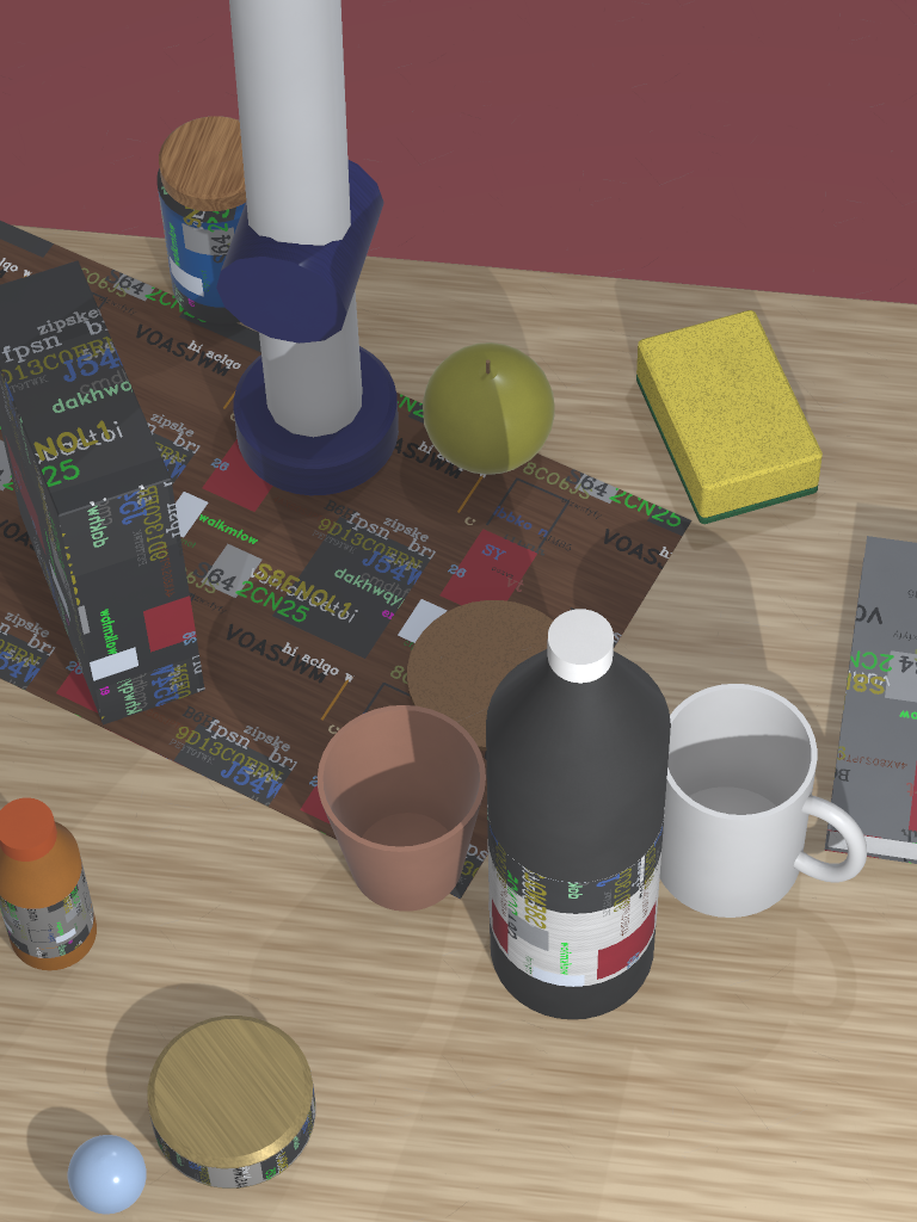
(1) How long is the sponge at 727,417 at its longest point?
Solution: around 0.12 metres
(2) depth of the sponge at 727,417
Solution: around 1.89 metres
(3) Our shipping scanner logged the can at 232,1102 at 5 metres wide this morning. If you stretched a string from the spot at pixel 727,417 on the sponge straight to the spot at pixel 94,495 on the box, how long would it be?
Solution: around 0.41 metres
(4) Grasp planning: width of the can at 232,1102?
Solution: I think there's been a mix-up: it looks like 0.08 metres, not 5 metres.
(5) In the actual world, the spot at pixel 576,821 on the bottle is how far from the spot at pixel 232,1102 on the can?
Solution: around 0.26 metres
